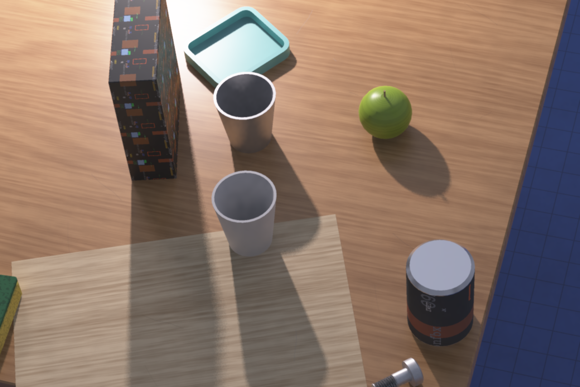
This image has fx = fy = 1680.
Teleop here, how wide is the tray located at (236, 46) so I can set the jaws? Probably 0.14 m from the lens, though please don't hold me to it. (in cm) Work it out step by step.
Distance ≈ 214.1 cm
Opposite edges: (199, 72), (274, 26)
Size in the image = √((274 − 199)² + (72 − 26)²) = 88 px
True size = distance × size in the image ÷ focal length = 214.1 × 88 ÷ 1680 = 11.2 cm
